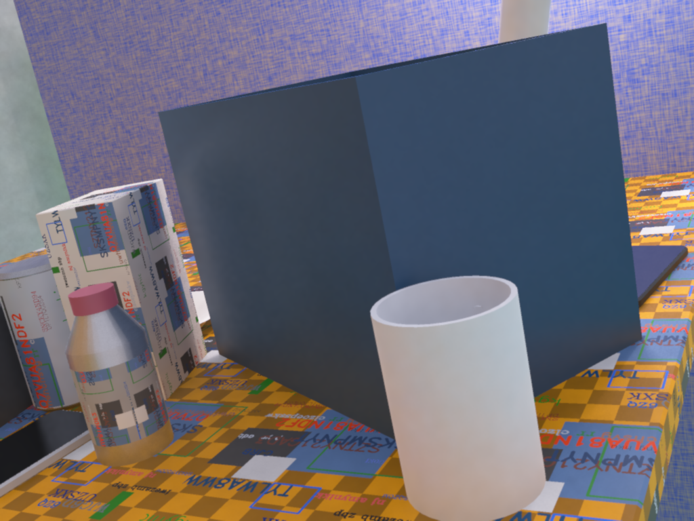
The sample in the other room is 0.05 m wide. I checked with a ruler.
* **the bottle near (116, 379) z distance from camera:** 0.51 m
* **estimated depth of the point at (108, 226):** 0.59 m
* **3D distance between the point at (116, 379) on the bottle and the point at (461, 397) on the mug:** 0.25 m
